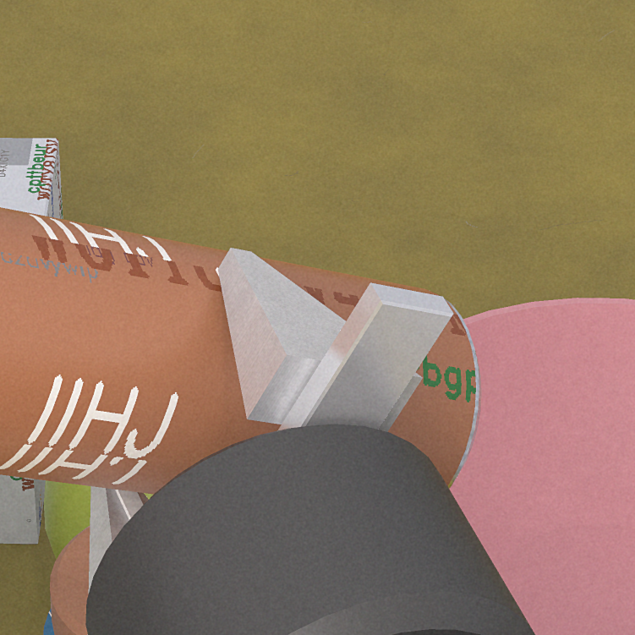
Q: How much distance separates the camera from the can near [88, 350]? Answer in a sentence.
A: The can near [88, 350] sits 20.8 in from the camera.
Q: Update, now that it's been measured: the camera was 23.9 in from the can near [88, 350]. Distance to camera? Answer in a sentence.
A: The camera sees the can near [88, 350] at a depth of 23.9 in.
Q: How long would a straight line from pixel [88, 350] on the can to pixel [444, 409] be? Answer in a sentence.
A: From pixel [88, 350] on the can to pixel [444, 409] it is 4 in.
